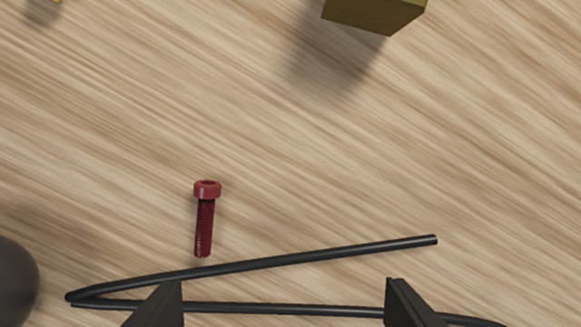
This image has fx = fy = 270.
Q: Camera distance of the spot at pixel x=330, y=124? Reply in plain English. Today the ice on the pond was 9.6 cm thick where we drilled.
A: Somewhere near 12.4 cm.
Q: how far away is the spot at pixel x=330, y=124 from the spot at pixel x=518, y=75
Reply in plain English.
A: approx 8.8 cm
